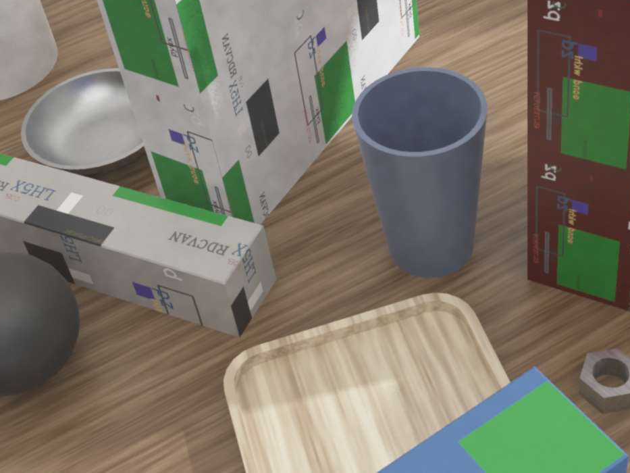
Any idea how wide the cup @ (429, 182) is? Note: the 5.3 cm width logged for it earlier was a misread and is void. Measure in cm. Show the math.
Distance from the camera ≈ 54.9 cm
Endpoints: (365, 166), (480, 177)
Size in pixels = √((480 − 365)² + (177 − 166)²) = 116 px
Focal length ≈ 1110 px
Real size = distance from the camera × size in pixels ÷ focal length = 54.9 × 116 ÷ 1110 = 5.7 cm
